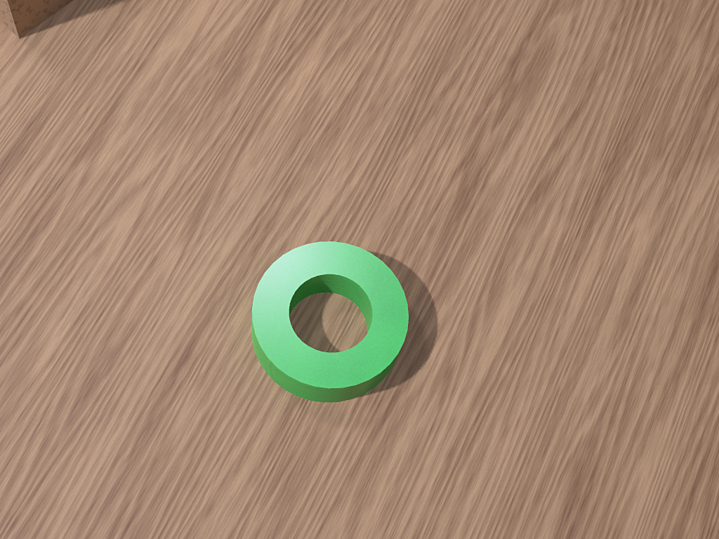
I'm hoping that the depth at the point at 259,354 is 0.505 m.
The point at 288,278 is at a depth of 0.413 m.
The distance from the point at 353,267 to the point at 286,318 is 0.034 m.
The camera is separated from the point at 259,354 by 0.412 m.
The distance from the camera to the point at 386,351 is 0.406 m.
